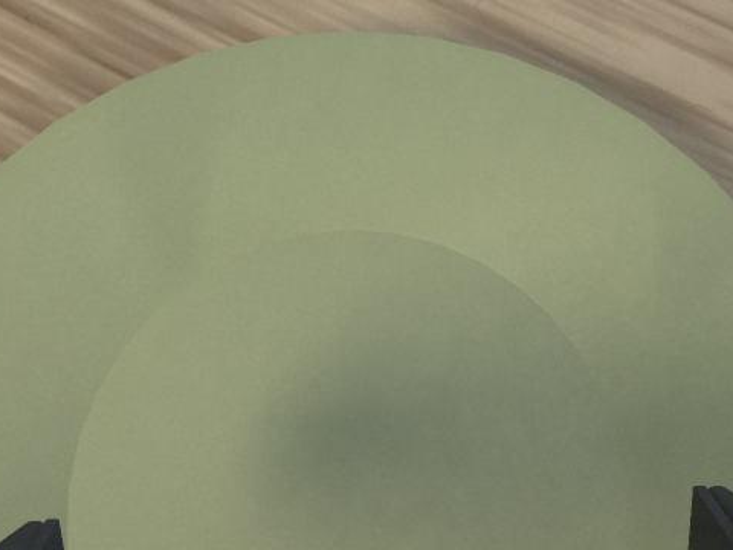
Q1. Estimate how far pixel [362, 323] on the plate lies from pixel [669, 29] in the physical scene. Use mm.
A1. 98

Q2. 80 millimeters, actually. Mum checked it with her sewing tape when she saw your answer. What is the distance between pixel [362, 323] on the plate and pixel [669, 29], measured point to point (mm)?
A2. 80

